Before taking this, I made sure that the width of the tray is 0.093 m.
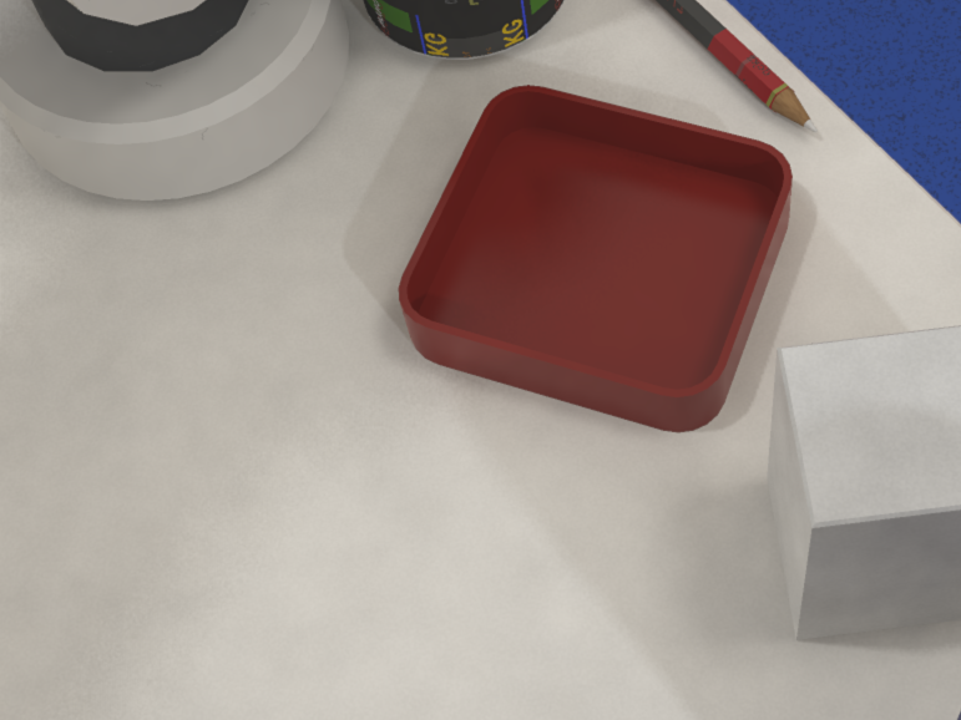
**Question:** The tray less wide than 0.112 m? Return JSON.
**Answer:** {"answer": true}

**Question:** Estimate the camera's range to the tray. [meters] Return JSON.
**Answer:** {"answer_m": 0.459}

